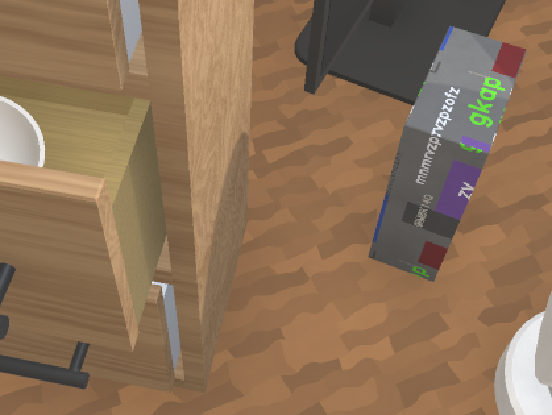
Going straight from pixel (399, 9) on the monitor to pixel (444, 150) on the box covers 33.1 centimeters.
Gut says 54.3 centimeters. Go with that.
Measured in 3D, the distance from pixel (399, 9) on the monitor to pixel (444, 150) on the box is 33.1 centimeters.
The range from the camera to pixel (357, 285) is 65.5 centimeters.
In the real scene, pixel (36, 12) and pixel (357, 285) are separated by 41.9 centimeters, point to point.
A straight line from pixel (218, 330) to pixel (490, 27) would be 44.4 centimeters long.
